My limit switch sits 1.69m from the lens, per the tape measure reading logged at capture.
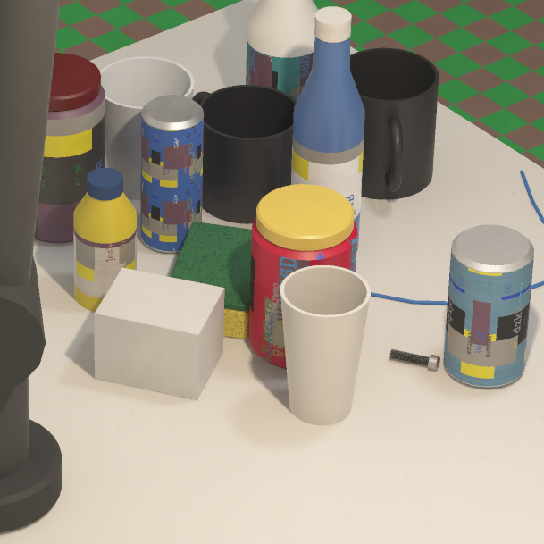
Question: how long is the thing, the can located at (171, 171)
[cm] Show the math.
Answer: Depth: about 284.7 cm
Opposite edges: (171, 253), (172, 95)
Apparent size = sqrt((172 - 171)^2 + (253 - 95)^2) = 158 px
Focal length: about 3320 px
True size = depth * apparent size / focal length = 284.7 * 158 / 3320 = 13.5 cm
